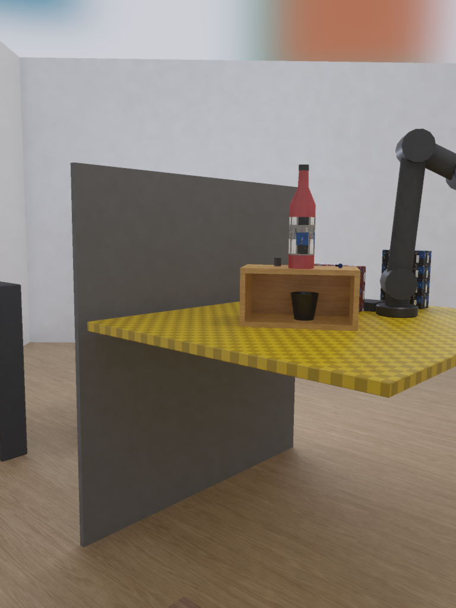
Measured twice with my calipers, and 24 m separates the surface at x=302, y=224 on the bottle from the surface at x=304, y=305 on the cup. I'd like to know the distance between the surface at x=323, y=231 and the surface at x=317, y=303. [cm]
335 cm

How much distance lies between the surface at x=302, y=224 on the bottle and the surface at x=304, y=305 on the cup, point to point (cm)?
That 24 m doesn't fit this picture. I'd estimate 24 cm.

